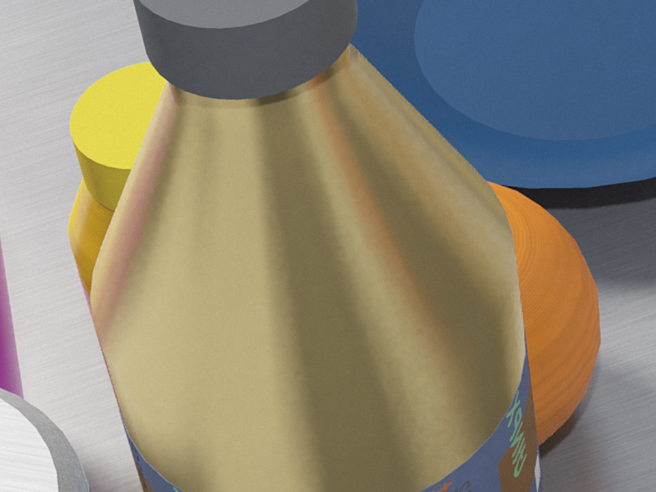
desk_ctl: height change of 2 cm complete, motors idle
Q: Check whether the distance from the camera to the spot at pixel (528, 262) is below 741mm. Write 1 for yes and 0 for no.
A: 1
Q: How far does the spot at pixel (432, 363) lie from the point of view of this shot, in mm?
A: 369mm
